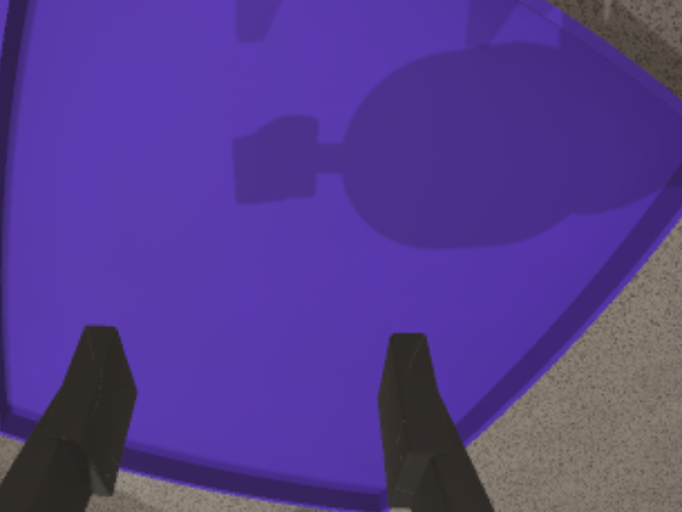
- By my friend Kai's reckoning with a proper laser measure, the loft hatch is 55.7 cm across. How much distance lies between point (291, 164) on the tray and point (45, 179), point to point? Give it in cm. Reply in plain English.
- Estimated: 9.5 cm.
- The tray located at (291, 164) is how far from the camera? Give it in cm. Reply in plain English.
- Around 18.2 cm.
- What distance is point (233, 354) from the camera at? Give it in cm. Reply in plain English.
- Roughly 24.1 cm.
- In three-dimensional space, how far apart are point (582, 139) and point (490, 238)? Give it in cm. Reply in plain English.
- 5.5 cm or so.
